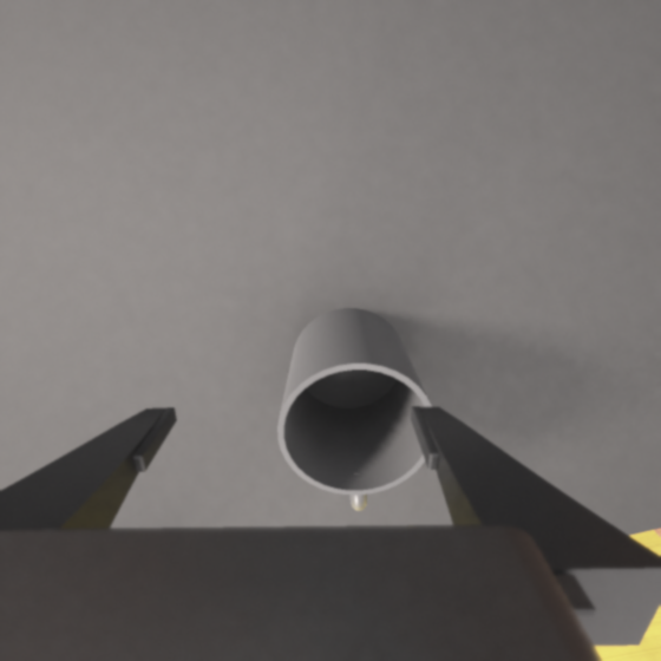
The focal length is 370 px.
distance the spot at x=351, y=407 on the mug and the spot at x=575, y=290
16.7 cm.
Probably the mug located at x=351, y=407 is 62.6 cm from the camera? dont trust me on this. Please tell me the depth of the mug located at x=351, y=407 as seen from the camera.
26.7 cm.
